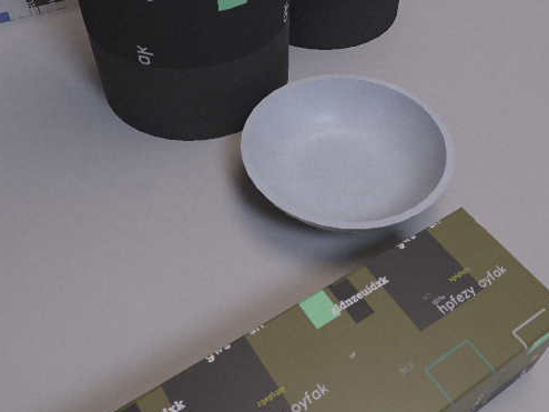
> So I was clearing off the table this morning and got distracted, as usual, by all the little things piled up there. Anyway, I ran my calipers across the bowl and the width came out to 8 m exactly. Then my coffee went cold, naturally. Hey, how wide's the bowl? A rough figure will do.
8 m can't be right. It looks like about 8 cm.
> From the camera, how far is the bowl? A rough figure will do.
26 cm
